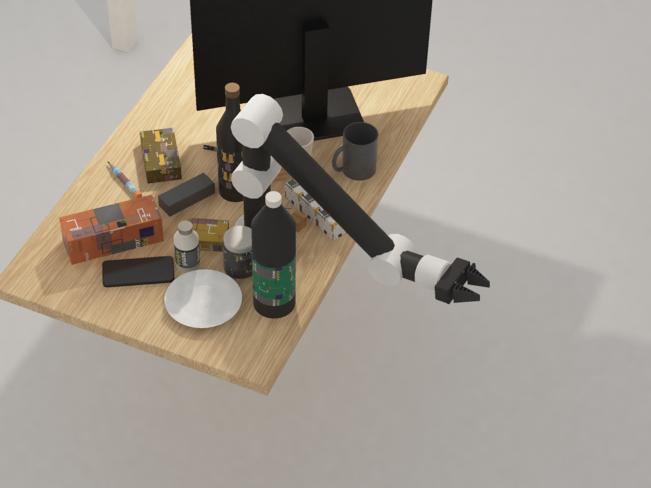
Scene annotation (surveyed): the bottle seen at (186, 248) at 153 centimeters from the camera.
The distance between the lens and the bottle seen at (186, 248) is 153 centimeters.
